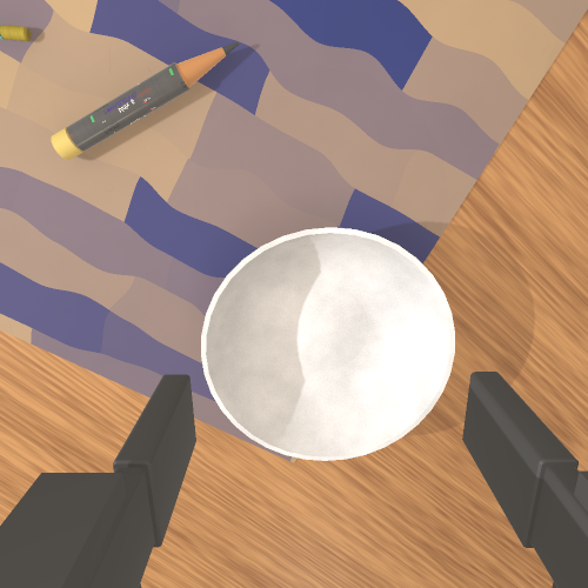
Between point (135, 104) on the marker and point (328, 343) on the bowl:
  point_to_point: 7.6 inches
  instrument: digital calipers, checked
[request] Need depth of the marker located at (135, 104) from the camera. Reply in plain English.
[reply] 10.3 inches from the camera.
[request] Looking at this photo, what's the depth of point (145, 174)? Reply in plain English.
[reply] 11.3 inches from the camera.
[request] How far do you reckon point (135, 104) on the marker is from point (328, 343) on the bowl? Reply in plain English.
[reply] Using the given value, 7.6 inches.
